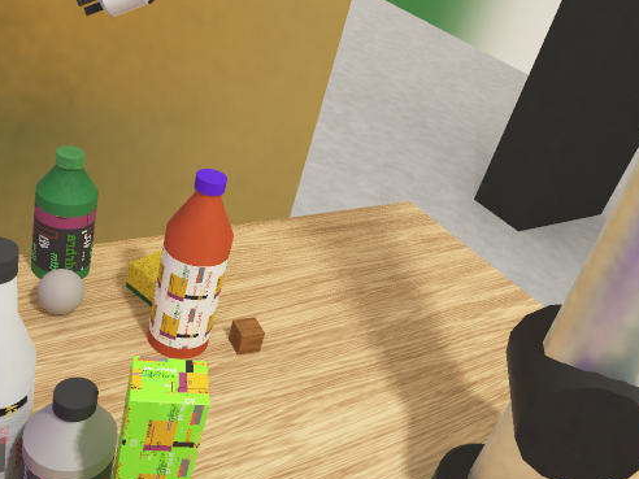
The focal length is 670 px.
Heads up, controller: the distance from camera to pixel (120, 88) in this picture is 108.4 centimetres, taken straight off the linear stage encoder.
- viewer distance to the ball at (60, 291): 69.4 centimetres.
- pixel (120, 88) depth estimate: 108.4 centimetres.
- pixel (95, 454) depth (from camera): 47.2 centimetres.
